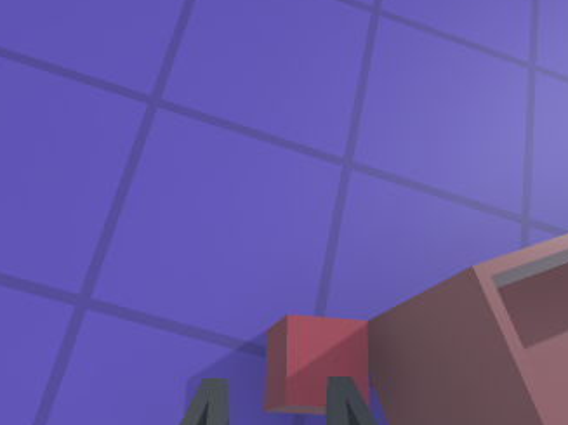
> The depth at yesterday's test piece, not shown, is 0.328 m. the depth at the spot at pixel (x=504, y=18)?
0.227 m
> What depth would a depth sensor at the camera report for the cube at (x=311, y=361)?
0.152 m
